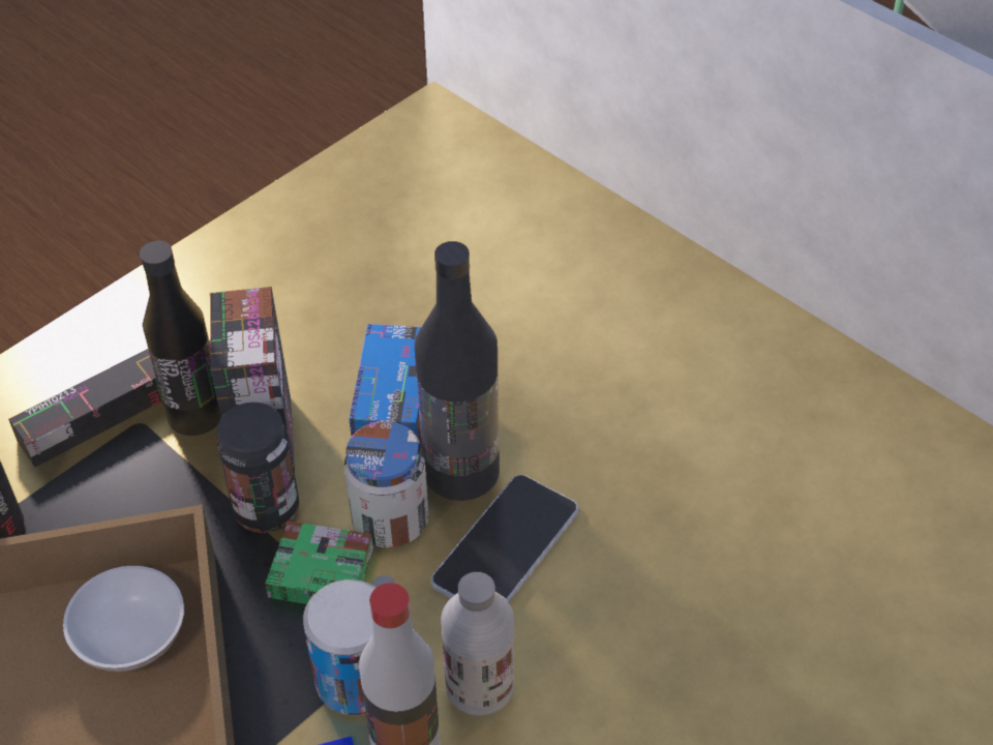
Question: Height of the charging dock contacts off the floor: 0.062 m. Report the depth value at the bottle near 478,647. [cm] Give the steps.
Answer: True span ≈ 5.9 cm
Opposite edges: (443, 643), (513, 643)
Span in the image = 513 - 443 = 70 px
Focal length ≈ 1530 px
Depth = focal length · true span / span in the image = 1530 · 5.9 / 70 = 129.0 cm
